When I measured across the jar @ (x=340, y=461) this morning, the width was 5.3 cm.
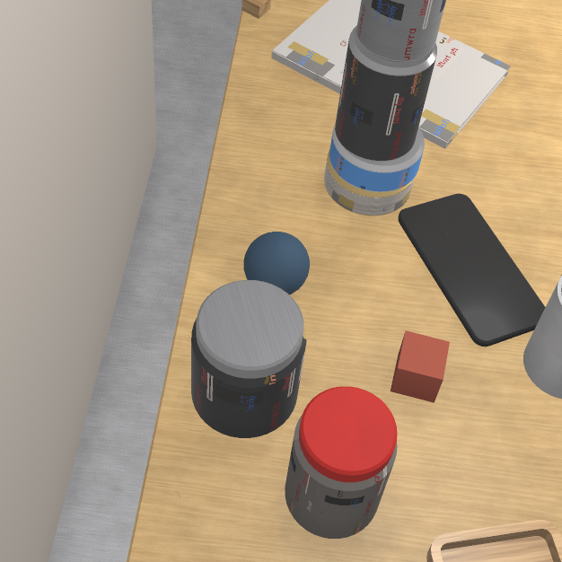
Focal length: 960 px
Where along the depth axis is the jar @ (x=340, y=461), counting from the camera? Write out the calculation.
Physical span ≈ 5.3 cm (your figure)
Opposite edges: (292, 446), (388, 478)
Span in pixels = √((388 − 292)² + (478 − 446)²) = 101 px
Depth = focal length × physical span / span in pixels = 960 × 5.3 / 101 = 50.4 cm
